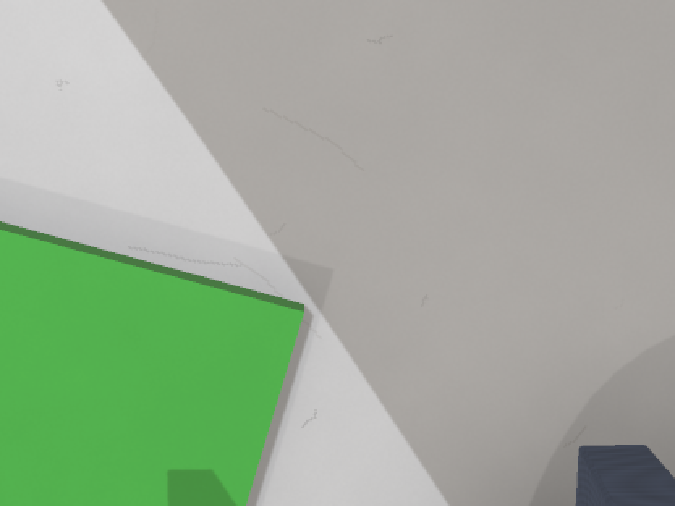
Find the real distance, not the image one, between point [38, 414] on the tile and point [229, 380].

Approximately 4.3 cm

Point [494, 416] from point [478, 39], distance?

Approximately 8.7 cm

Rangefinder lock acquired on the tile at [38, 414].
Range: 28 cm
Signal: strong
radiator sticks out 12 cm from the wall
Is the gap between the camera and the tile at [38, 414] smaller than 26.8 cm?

No

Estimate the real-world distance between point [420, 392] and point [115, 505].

Approximately 7.9 cm

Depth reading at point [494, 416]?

Approximately 29.3 cm

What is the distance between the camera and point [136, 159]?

Approximately 27.4 cm

